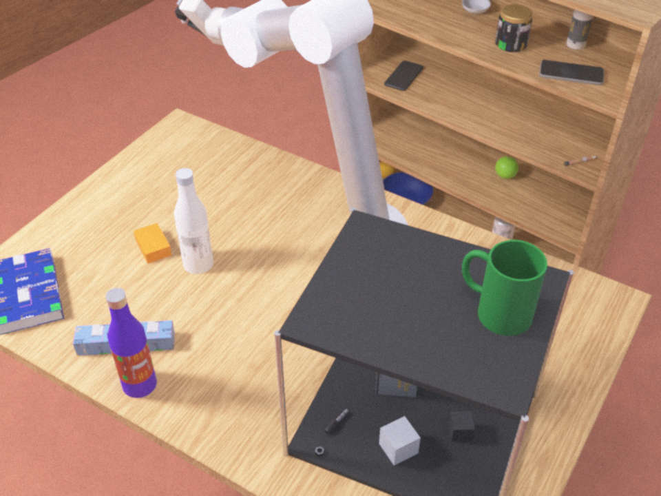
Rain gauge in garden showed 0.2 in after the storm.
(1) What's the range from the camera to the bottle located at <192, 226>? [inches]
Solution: 60.4 in
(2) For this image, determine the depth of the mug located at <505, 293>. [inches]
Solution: 41.8 in
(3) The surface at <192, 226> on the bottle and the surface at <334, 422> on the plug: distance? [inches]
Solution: 18 in
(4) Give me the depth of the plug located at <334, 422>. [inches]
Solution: 53.3 in
